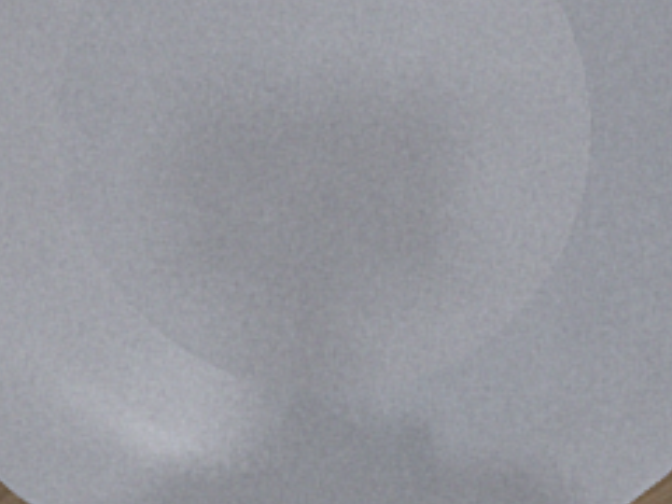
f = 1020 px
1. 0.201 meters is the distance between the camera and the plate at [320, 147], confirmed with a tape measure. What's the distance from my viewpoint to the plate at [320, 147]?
It's 0.201 meters, as stated.
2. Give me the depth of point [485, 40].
That's 0.193 meters.
